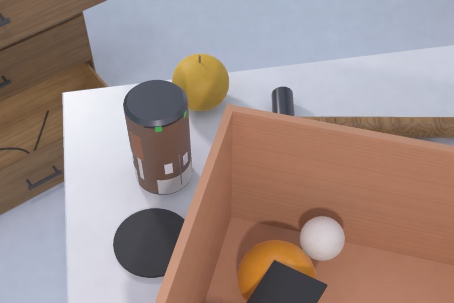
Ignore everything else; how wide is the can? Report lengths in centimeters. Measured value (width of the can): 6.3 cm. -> 6.3 centimeters
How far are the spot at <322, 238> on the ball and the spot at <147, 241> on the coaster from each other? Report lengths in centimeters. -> roughly 19.6 centimeters
